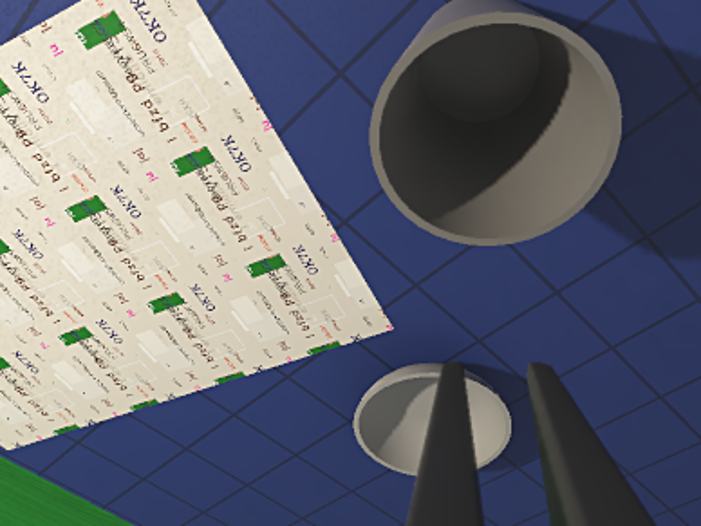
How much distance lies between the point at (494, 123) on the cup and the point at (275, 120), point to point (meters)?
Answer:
0.098 m
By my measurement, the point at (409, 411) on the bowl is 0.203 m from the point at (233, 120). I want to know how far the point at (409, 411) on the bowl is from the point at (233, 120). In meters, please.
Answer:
0.203 m
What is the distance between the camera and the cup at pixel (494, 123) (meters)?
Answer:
0.264 m
